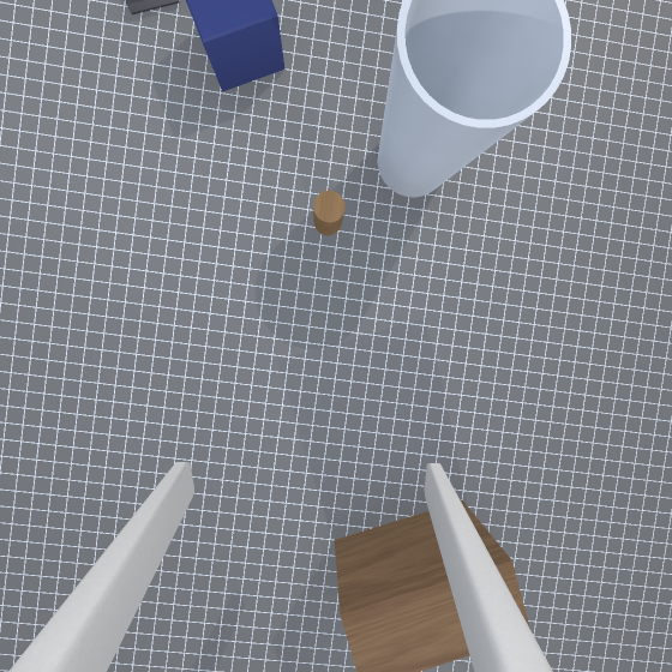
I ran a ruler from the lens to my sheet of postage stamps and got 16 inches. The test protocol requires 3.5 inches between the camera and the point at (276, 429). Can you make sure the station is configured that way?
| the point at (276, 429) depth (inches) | 9.3 |
